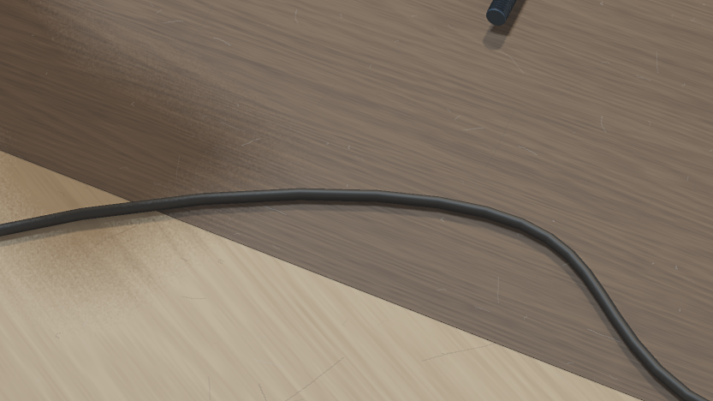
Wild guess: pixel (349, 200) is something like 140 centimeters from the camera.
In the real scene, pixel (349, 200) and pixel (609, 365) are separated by 14.2 centimeters, point to point.
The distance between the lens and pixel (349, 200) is 107 centimeters.
